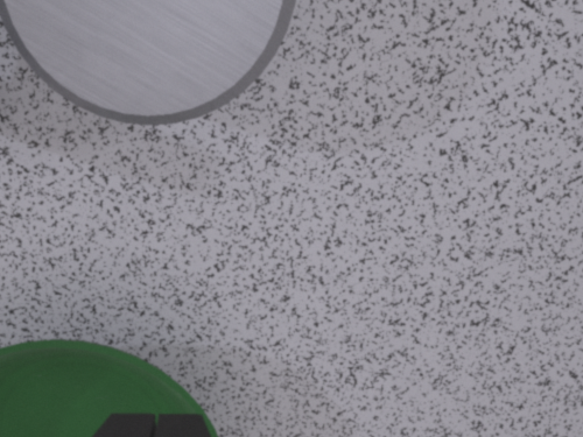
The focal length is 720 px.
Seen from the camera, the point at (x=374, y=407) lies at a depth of 295 mm.
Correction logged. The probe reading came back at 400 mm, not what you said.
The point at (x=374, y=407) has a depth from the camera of 400 mm.
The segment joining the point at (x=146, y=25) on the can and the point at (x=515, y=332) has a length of 247 mm.
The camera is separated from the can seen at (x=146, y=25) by 267 mm.
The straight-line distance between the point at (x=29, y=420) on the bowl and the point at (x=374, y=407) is 190 mm.
